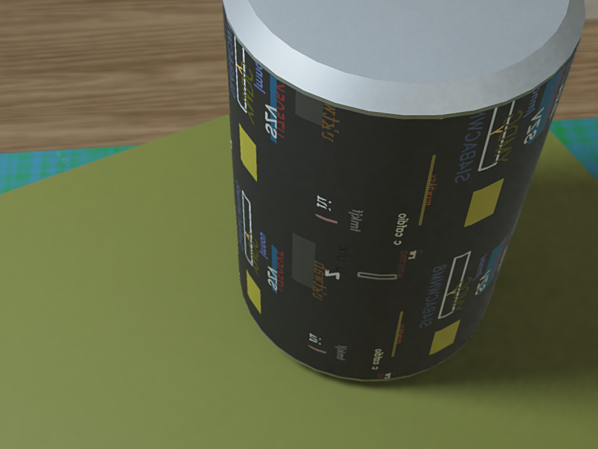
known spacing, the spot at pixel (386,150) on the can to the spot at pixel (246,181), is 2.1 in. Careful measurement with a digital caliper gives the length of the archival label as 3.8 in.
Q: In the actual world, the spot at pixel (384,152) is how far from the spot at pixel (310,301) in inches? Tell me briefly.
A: I get 2.7 in.
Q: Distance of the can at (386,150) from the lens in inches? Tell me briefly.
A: That's 7.6 in.
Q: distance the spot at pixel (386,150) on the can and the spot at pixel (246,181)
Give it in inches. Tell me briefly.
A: Straight line: 2.1 in.
